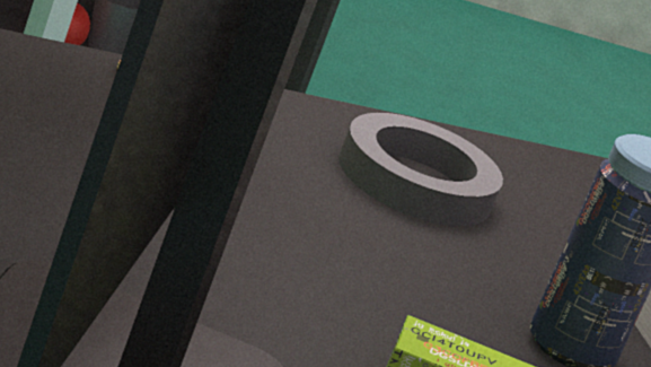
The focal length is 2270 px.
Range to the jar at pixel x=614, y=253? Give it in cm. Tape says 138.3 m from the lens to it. About 138.3 centimetres, going by the photo. Is 138.3 m a typo?
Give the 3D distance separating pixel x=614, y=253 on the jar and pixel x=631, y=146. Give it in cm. 6.7 centimetres
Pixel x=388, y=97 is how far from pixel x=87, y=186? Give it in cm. 271.1 centimetres
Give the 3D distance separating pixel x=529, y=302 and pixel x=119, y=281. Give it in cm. 50.9 centimetres
